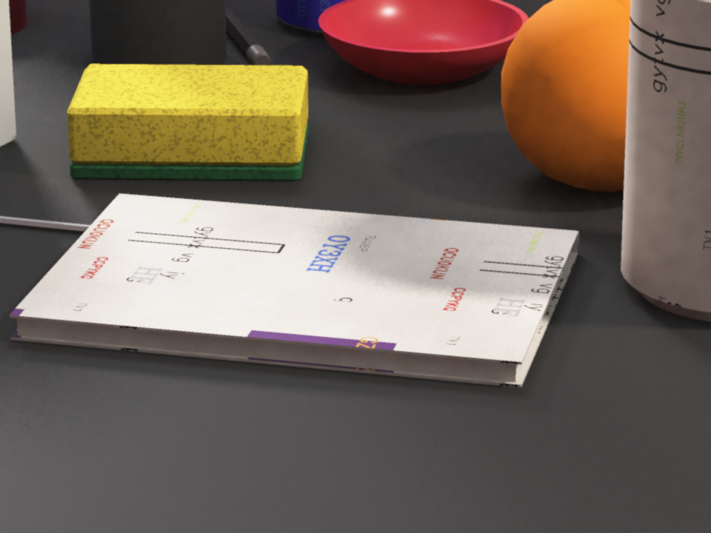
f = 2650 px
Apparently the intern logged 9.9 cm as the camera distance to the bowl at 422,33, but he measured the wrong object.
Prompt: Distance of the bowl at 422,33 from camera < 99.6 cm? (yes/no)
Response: No

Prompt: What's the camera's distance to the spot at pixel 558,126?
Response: ~98.5 cm

